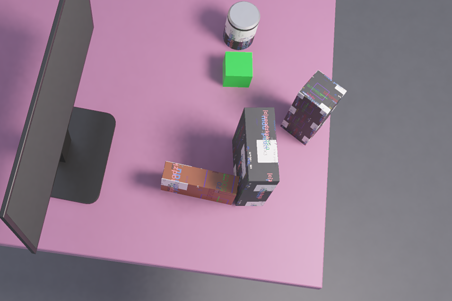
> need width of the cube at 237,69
0.07 metres
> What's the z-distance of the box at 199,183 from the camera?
1.4 metres
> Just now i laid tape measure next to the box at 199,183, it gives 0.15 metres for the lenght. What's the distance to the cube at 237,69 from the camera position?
1.42 metres
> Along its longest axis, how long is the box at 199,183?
0.15 metres
